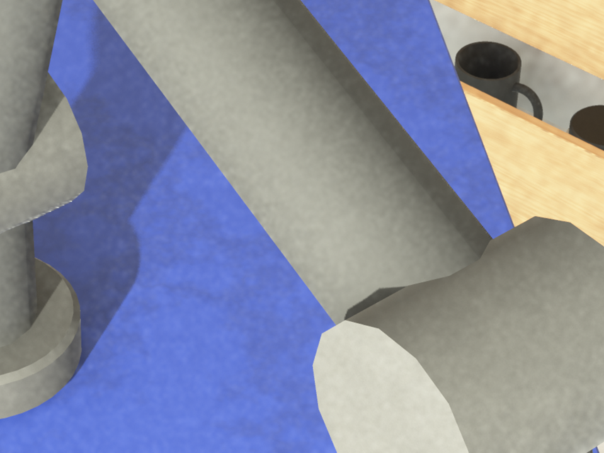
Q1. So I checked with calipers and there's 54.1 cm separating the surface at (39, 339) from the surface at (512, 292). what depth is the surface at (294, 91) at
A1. 100.5 cm

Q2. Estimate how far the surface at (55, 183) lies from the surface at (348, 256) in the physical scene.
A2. 41.7 cm

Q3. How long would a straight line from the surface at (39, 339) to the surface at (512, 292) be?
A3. 54.1 cm

